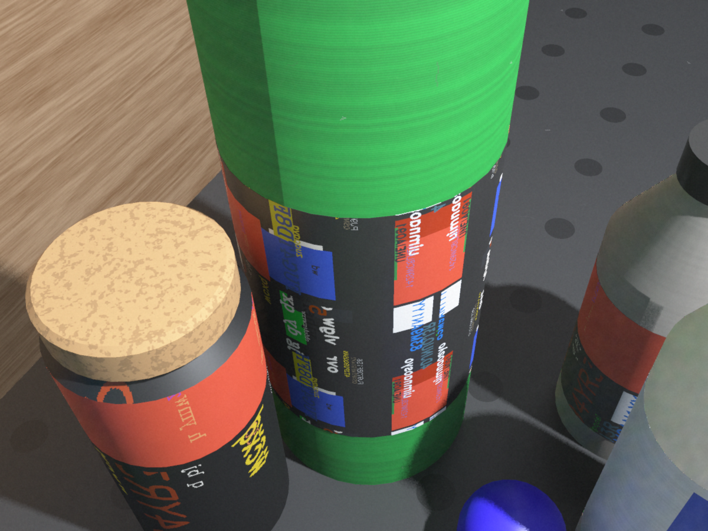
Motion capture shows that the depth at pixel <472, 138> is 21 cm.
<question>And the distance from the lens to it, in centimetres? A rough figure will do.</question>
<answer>21 cm</answer>
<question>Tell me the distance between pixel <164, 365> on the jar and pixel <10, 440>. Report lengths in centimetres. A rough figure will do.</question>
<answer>20 cm</answer>
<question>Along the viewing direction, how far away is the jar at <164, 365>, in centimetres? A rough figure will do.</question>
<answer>22 cm</answer>
